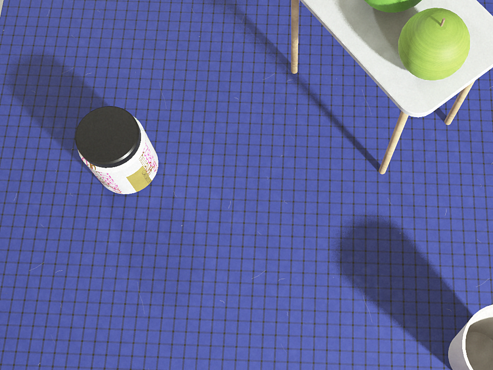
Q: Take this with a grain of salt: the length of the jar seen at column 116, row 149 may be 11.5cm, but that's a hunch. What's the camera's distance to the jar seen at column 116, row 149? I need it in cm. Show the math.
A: Real span ≈ 11.7 cm
Edges: (88, 114), (147, 184)
Span in pixels = √((147 - 88)² + (184 - 114)²) = 92 px
Focal length ≈ 610 px
Distance from the camera = focal length · real span / span in pixels = 610 · 11.7 / 92 = 77.6 cm
